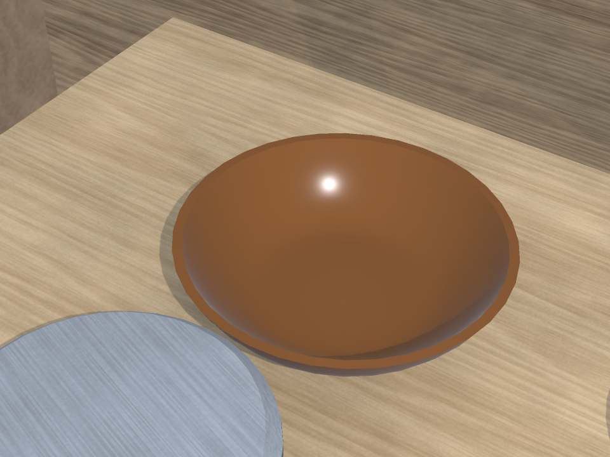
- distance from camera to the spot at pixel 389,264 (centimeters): 32.4
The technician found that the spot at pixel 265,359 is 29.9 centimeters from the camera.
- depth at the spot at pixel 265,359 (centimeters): 29.9
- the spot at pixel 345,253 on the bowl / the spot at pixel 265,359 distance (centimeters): 5
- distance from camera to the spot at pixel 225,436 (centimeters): 23.5
